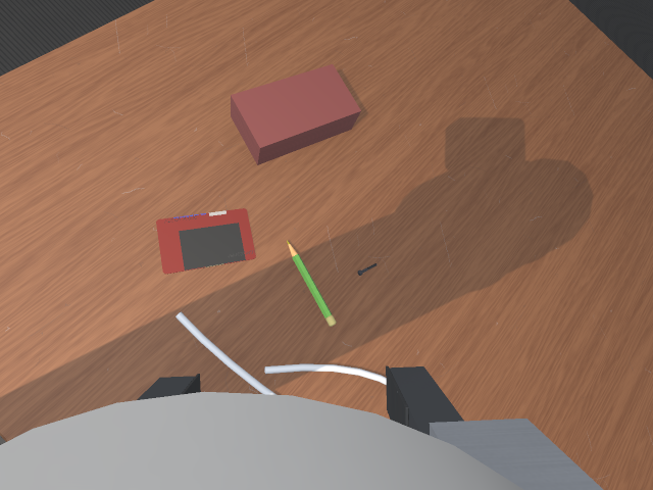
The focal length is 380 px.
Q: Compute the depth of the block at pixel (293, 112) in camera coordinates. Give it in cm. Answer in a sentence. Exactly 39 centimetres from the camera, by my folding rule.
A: The scene depth at the block at pixel (293, 112) is 39 centimetres.
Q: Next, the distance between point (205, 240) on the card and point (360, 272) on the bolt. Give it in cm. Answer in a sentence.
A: The segment joining point (205, 240) on the card and point (360, 272) on the bolt has a length of 15.8 centimetres.
